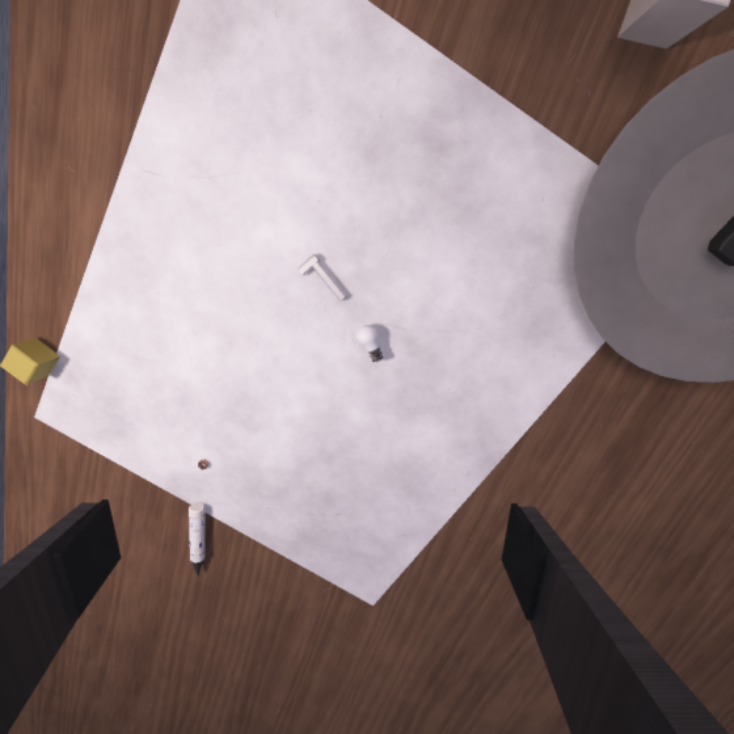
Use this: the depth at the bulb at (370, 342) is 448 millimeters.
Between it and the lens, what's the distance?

448 millimeters

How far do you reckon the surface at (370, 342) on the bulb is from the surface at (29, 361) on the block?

398 millimeters

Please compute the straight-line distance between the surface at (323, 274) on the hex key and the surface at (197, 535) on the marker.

396 millimeters

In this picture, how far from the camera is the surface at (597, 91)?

375 millimeters

